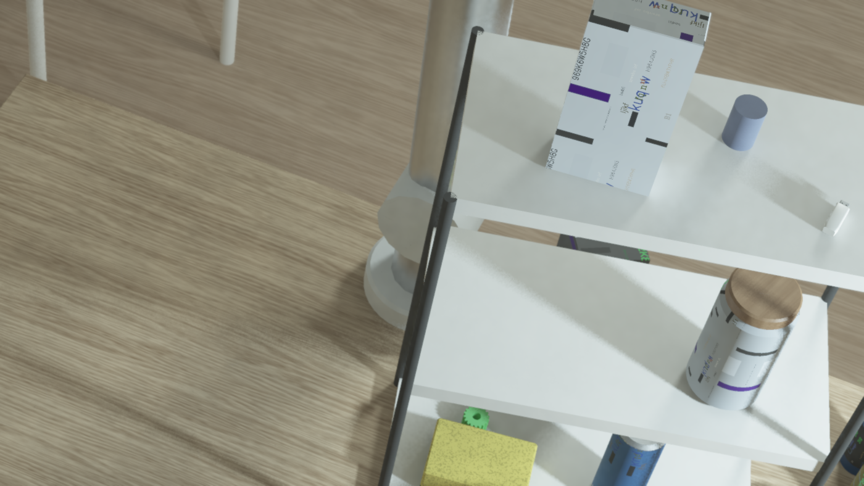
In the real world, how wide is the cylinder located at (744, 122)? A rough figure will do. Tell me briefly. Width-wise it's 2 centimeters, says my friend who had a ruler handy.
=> 2 centimeters, going by the figure you gave.
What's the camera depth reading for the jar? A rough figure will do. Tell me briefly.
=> It's 111 centimeters away.
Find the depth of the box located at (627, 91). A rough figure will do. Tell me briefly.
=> The camera is 97 centimeters from the box located at (627, 91).
